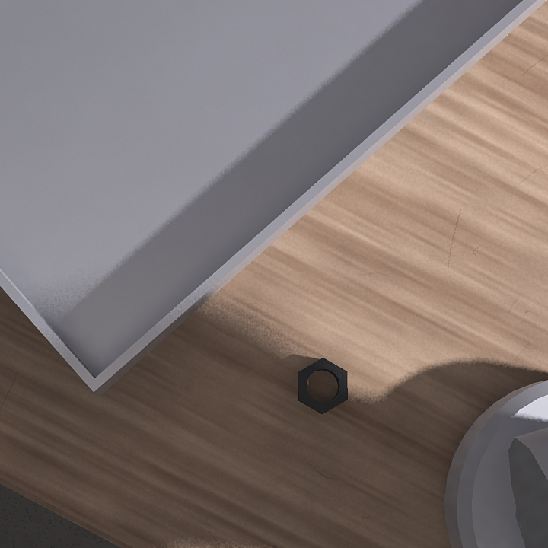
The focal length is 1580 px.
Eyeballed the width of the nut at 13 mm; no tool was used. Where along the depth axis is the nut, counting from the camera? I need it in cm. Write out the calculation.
Physical span ≈ 1.6 cm
Endpoints: (297, 385), (347, 385)
Apparent span = 347 - 297 = 50 px
Distance from the camera = focal length × physical span / apparent span = 1580 × 1.6 / 50 = 50.6 cm
